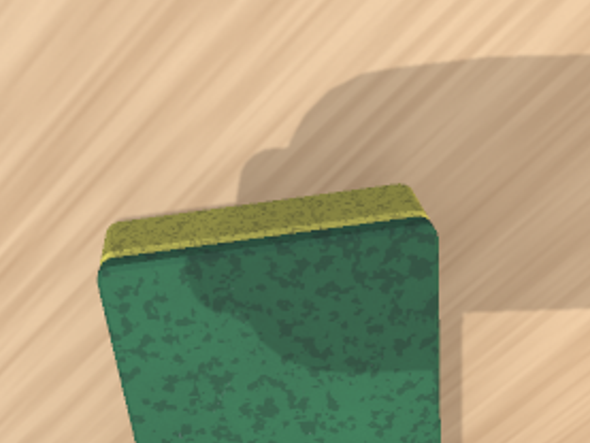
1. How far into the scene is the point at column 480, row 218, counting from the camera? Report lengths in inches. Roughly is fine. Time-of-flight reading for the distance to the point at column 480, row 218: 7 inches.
7
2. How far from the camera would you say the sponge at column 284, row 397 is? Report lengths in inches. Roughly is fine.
7
